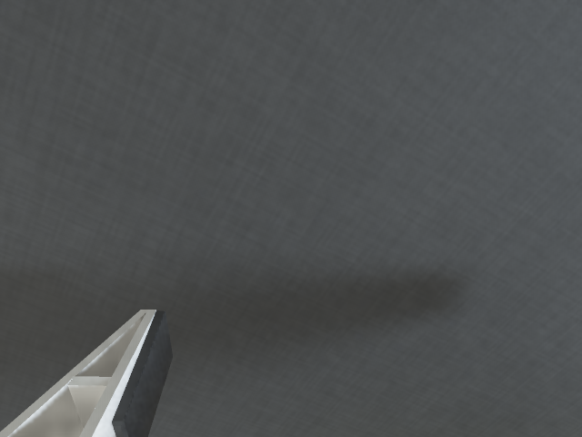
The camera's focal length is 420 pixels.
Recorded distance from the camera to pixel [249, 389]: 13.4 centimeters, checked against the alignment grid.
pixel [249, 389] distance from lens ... 13.4 centimeters
